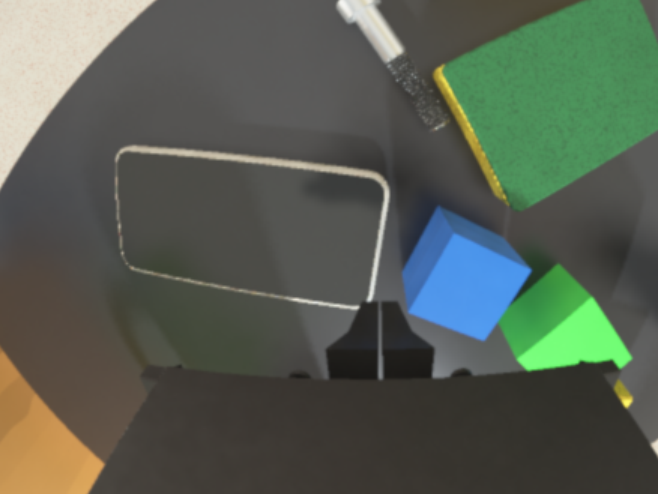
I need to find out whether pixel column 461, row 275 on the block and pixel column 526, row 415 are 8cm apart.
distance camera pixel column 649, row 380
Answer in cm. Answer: 21cm
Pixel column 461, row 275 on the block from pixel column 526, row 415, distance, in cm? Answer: 10cm
